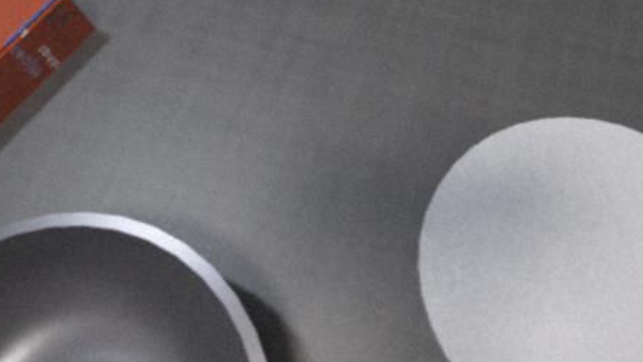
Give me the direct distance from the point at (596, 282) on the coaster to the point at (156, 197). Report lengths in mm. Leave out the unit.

121

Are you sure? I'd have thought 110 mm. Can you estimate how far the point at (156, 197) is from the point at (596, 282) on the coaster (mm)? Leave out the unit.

121

